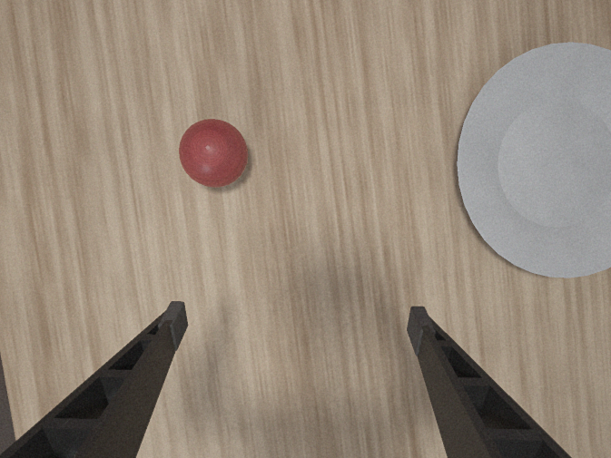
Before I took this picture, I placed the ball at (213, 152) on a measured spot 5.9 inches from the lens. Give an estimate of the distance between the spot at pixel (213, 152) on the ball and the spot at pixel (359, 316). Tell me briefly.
Straight line: 4.5 inches.
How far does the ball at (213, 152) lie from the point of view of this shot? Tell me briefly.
5.9 inches from the camera.
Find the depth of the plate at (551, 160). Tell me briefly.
That's 7.6 inches.
